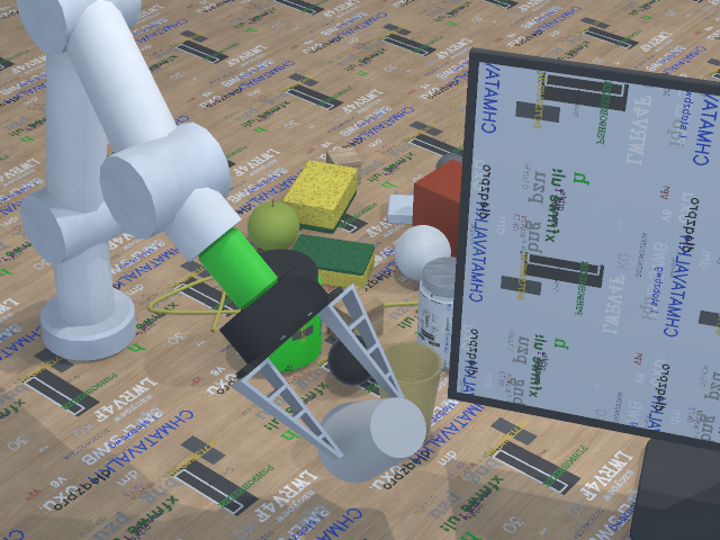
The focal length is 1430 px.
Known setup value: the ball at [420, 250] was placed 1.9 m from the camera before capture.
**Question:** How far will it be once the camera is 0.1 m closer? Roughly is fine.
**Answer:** 1.8 m.

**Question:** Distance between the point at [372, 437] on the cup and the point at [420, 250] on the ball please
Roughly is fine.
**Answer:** 0.5 m.

